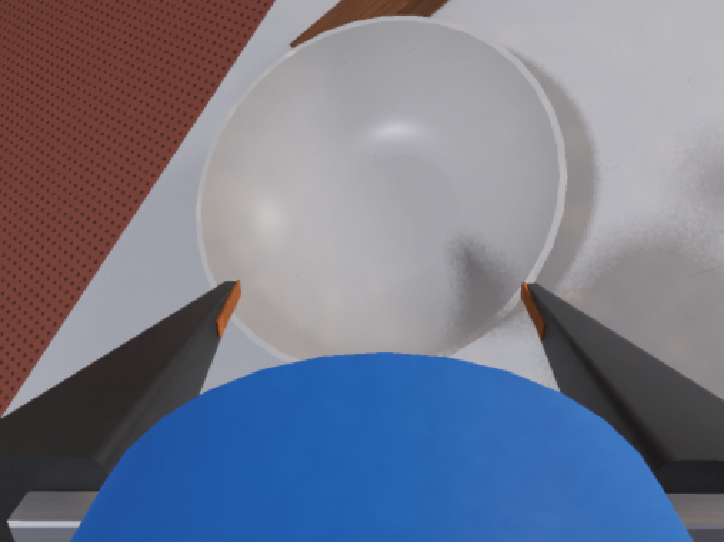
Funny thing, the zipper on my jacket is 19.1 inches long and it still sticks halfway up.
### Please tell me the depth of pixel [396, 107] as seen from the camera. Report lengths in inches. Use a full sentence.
The scene depth at pixel [396, 107] is 11.8 inches.

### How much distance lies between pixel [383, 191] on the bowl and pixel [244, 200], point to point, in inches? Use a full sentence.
A straight line from pixel [383, 191] on the bowl to pixel [244, 200] would be 3 inches long.

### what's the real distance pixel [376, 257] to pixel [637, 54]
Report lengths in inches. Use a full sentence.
Between pixel [376, 257] and pixel [637, 54], the distance is 6.9 inches.

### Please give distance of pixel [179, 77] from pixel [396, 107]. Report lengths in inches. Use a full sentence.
The Euclidean distance from pixel [179, 77] to pixel [396, 107] measures 54.6 inches.

